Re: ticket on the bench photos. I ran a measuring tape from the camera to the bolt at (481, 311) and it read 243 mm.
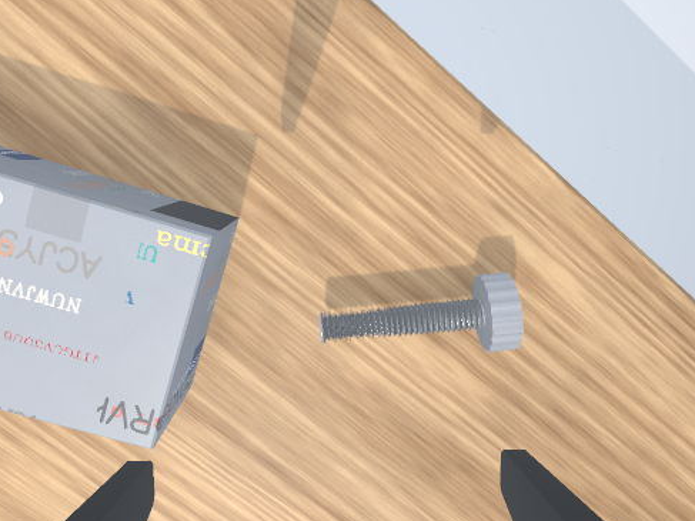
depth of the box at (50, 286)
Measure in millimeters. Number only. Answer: 200
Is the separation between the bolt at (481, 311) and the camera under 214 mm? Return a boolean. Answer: false
